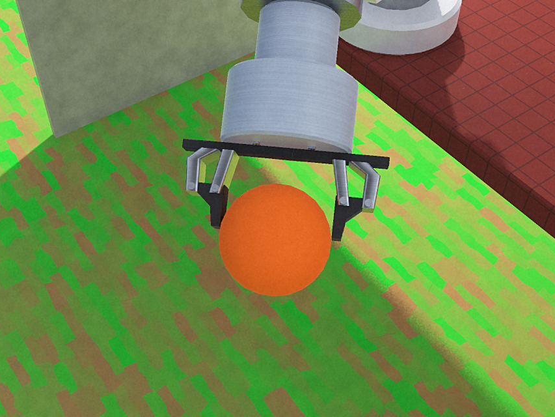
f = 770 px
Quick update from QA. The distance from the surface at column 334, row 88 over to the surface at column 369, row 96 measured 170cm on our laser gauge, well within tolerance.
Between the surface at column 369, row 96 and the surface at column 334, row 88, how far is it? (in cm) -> 170
